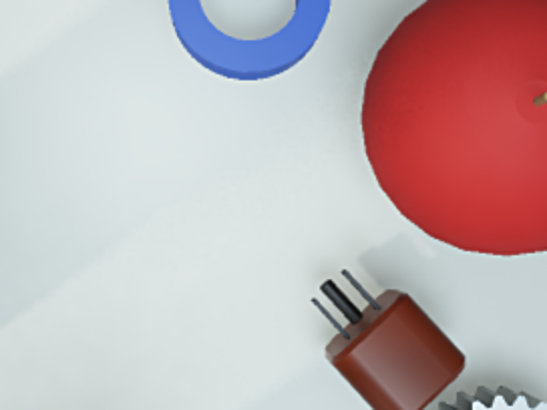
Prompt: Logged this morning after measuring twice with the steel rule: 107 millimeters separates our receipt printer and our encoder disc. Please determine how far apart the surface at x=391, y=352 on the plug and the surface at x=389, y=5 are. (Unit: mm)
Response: 117 millimeters.

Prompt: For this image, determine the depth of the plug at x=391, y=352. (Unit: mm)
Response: 328 millimeters.

